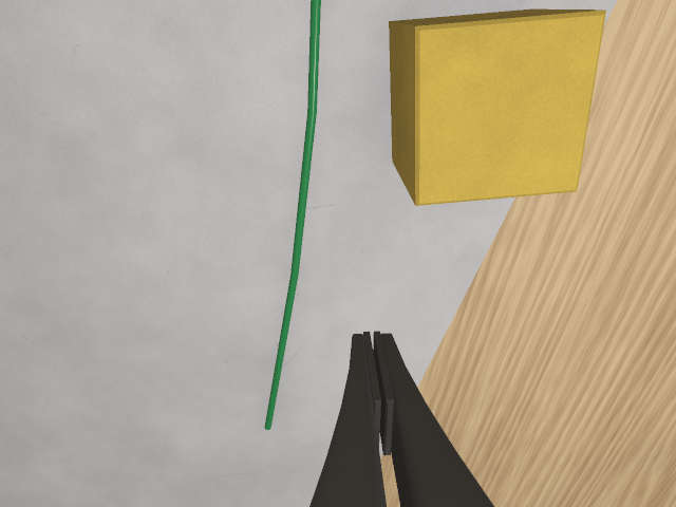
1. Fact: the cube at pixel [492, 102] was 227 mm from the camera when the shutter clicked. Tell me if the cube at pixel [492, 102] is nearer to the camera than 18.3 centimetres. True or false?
False
